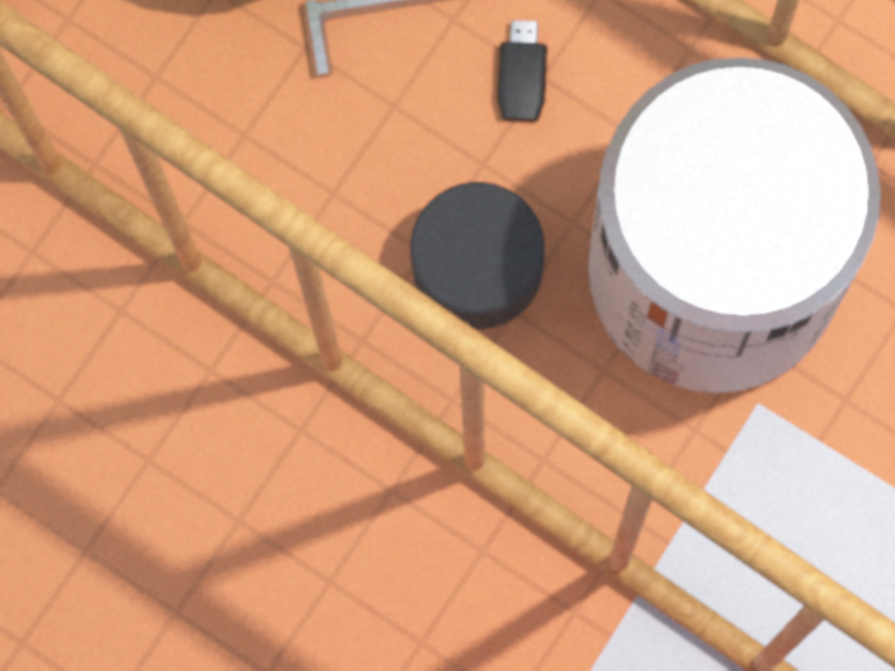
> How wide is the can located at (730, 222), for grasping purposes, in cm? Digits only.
7.1
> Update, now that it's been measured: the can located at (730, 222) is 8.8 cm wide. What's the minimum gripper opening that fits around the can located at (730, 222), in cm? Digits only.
8.8
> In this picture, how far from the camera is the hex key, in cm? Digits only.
124.2
